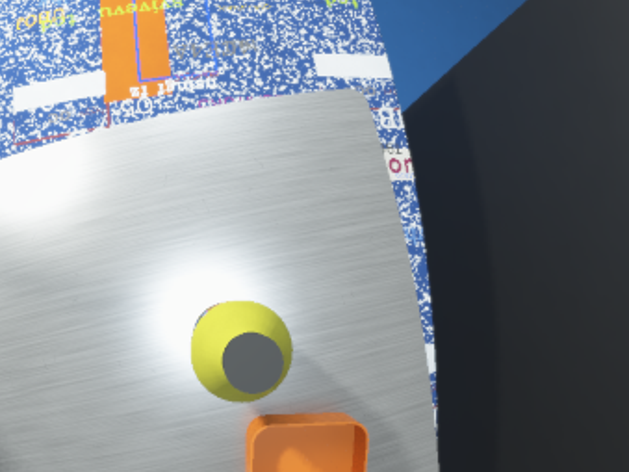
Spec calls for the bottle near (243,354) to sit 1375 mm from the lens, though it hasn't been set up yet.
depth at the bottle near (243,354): 213 mm
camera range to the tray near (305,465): 396 mm
